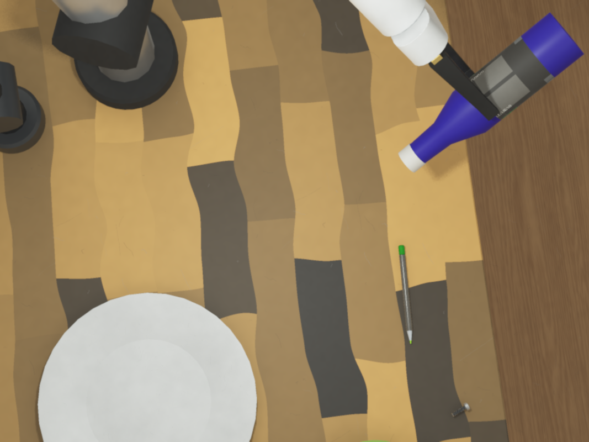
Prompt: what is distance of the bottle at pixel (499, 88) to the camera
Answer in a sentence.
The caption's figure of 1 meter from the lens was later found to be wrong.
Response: That's 1.23 meters.

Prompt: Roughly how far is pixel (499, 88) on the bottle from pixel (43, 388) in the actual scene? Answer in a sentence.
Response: It comes to 0.64 meters.

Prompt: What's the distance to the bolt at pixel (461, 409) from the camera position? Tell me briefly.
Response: Approximately 1.35 meters.

